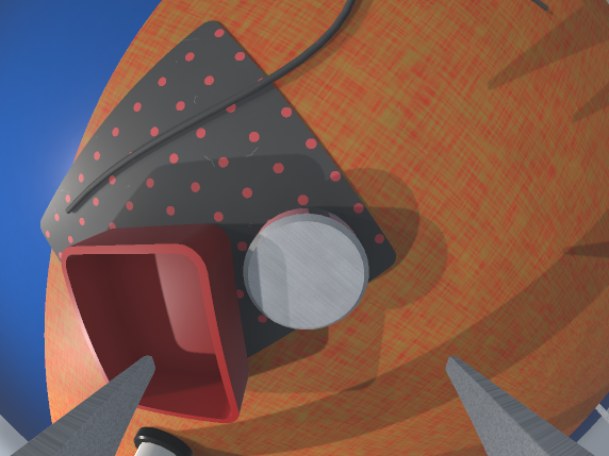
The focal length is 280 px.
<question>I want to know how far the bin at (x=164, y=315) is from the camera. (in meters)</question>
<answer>0.222 metres</answer>
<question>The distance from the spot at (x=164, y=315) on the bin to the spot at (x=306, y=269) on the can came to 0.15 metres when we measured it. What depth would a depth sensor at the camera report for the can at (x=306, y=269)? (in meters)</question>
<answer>0.181 metres</answer>
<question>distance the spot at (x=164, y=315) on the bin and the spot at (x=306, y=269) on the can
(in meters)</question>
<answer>0.15 metres</answer>
